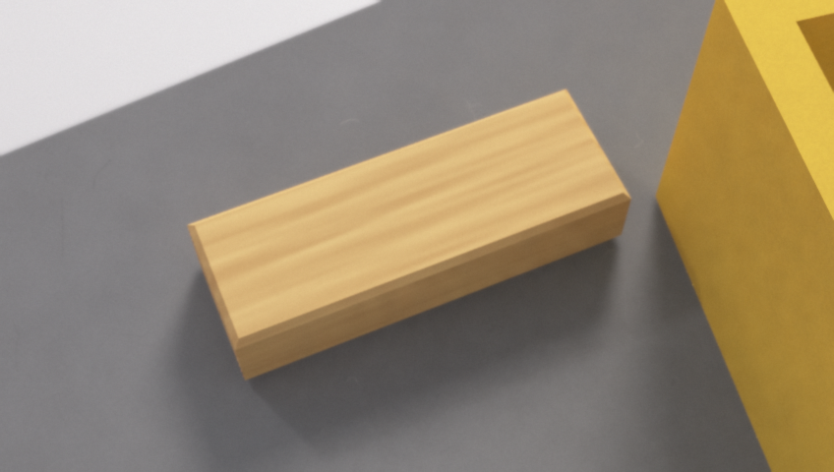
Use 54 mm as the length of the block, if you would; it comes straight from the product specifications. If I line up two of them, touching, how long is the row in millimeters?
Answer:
108 mm.
